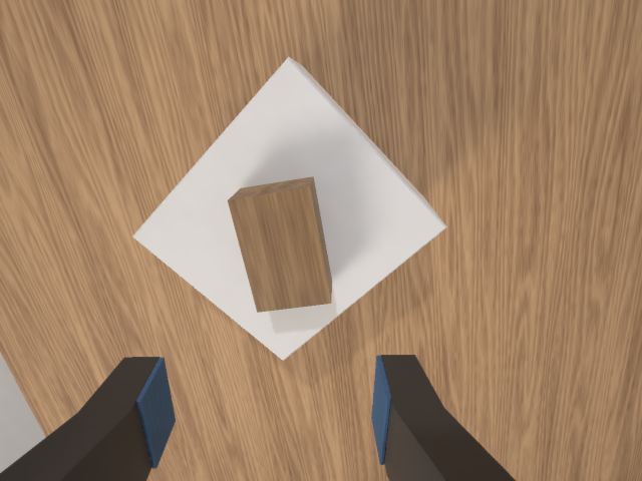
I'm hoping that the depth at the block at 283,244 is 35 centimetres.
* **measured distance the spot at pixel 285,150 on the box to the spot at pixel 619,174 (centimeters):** 18
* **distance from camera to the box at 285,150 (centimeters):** 16
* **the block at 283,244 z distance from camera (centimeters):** 15
